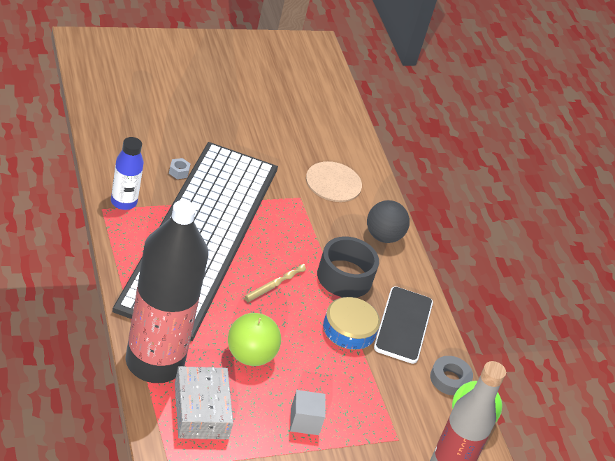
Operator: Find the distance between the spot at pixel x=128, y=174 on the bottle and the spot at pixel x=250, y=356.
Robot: Just about 38 cm.
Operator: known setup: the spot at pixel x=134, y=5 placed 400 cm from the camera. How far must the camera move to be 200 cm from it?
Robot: That comes to 200 cm.
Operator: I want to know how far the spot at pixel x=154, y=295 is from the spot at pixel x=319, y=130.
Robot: I get 72 cm.
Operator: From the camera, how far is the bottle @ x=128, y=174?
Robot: 217 cm from the camera.
